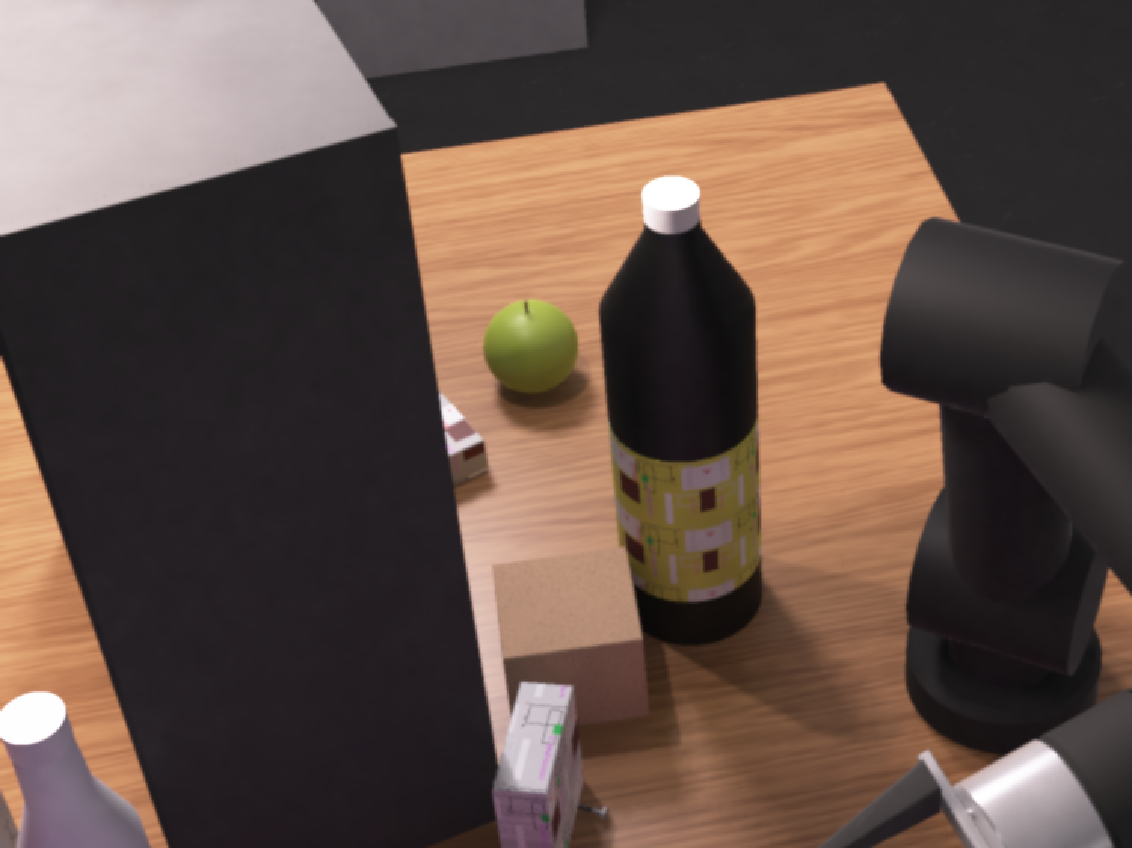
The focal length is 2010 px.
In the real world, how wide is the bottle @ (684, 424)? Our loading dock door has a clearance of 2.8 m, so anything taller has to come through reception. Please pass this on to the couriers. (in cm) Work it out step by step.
Depth: about 114.0 cm
Opposite edges: (606, 413), (756, 409)
Apparent size = sqrt((756 - 606)^2 + (413 - 409)^2) = 150 px
Real size = depth * apparent size / focal length = 114.0 * 150 / 2010 = 8.5 cm
